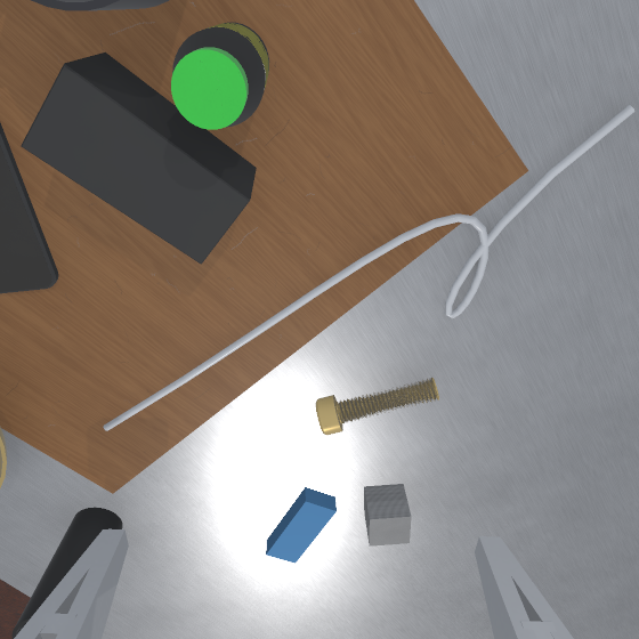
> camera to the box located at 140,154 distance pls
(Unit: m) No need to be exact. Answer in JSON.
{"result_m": 0.27}
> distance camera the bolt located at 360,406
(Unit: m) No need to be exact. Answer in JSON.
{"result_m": 0.43}
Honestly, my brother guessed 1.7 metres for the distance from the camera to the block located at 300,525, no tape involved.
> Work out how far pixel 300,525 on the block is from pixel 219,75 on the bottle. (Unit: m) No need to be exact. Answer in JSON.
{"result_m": 0.42}
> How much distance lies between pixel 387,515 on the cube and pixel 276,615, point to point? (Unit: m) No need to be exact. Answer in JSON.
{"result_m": 0.24}
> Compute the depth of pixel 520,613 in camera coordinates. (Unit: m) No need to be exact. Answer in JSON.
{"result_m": 0.08}
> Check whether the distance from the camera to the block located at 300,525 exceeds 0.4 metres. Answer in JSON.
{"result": true}
